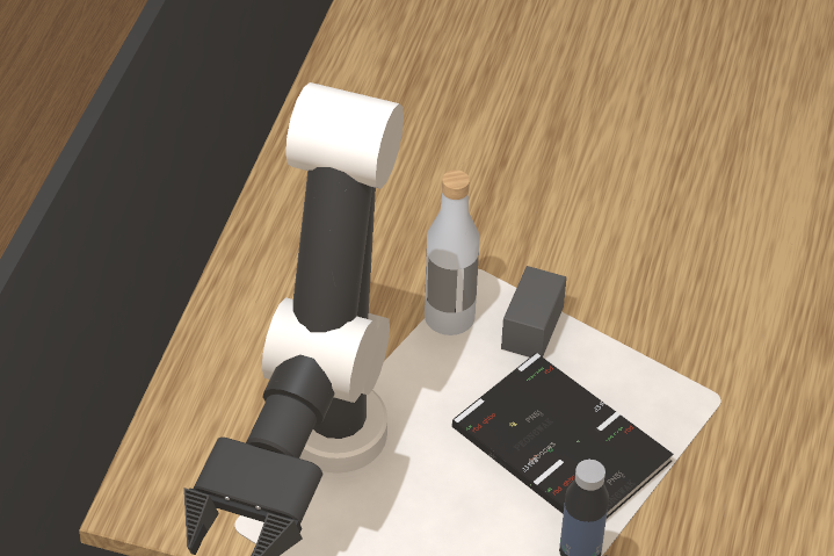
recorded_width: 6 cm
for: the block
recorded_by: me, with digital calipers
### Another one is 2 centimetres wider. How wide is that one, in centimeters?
It works out to 8 centimetres.

